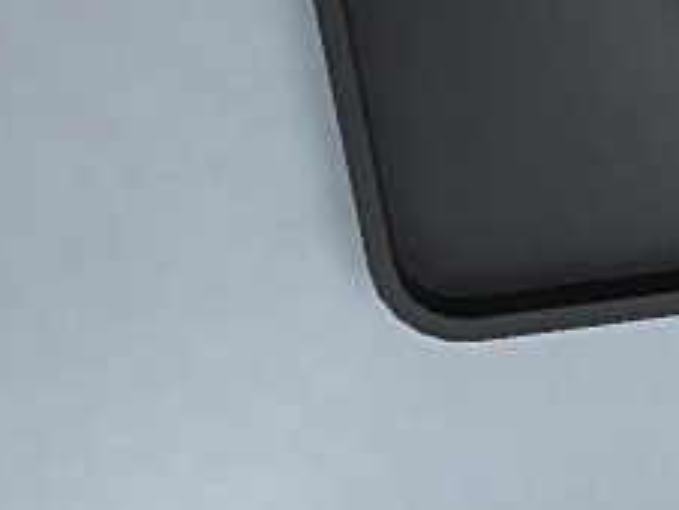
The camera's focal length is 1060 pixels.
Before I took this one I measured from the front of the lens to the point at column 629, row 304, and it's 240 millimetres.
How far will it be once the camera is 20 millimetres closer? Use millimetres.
220 millimetres
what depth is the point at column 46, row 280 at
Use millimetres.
Approximately 265 millimetres
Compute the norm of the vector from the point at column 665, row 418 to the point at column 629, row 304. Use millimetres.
Approximately 43 millimetres
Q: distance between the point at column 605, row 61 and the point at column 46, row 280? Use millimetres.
Approximately 145 millimetres
